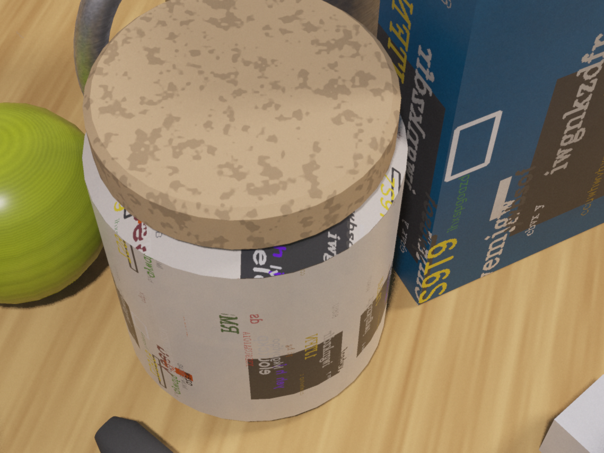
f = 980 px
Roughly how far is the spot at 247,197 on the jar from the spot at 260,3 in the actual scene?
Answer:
6.1 centimetres
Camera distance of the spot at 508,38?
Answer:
22.5 centimetres
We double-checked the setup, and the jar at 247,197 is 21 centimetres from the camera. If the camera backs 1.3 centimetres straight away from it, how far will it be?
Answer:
22.3 centimetres
